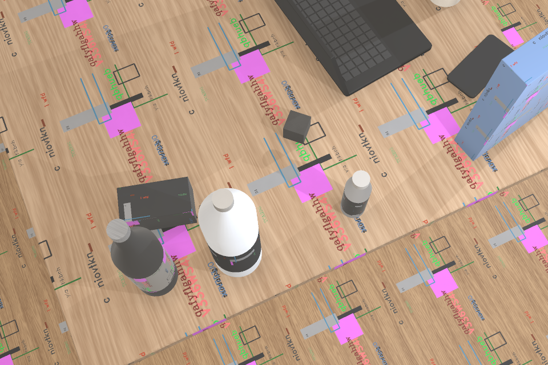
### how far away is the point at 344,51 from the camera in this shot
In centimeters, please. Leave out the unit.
132.6

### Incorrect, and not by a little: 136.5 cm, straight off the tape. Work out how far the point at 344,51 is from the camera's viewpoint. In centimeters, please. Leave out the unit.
136.5

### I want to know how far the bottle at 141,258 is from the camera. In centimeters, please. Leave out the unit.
100.5

